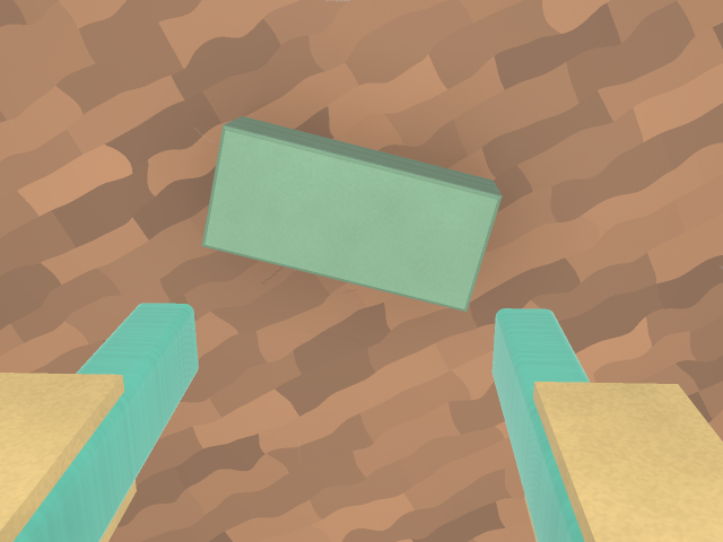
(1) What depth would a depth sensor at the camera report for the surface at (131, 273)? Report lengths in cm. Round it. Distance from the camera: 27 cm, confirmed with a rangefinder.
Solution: 27 cm.
